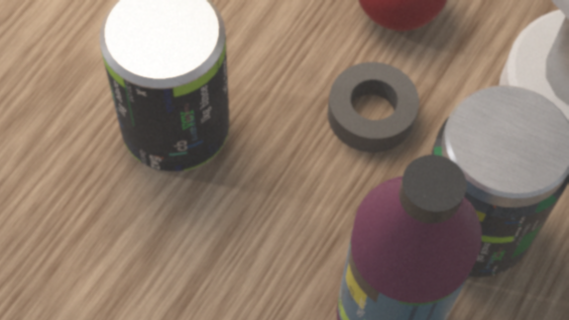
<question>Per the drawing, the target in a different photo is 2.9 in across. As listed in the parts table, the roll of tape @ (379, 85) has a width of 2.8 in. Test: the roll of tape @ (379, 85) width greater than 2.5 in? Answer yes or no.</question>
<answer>Yes.</answer>
